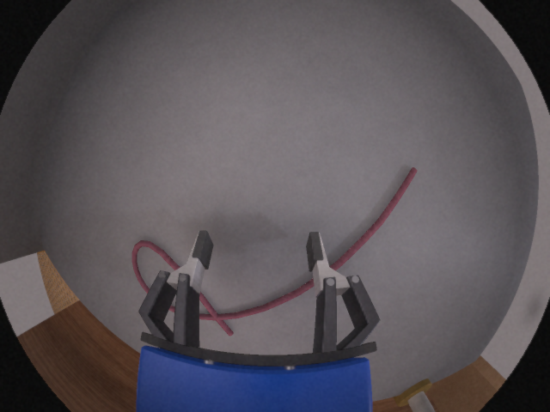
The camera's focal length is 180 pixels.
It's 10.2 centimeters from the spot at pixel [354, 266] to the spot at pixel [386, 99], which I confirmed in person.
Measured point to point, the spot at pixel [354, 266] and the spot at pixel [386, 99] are 10.2 centimeters apart.
